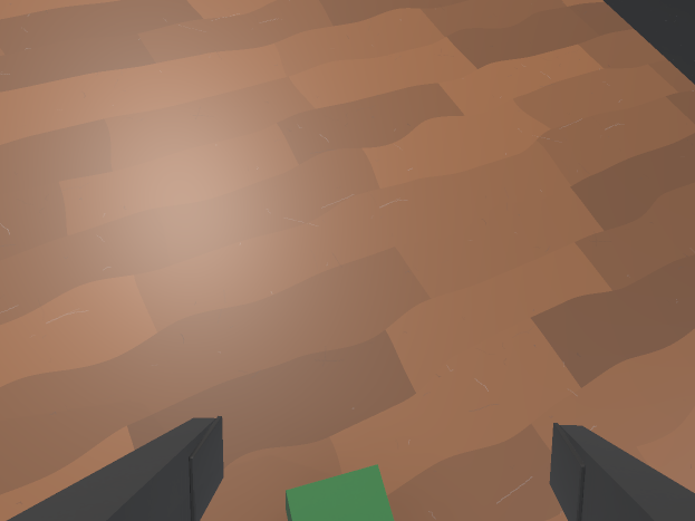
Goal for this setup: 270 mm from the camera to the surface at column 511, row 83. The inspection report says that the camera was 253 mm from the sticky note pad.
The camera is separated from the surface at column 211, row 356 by 247 mm.
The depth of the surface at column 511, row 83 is 361 mm.
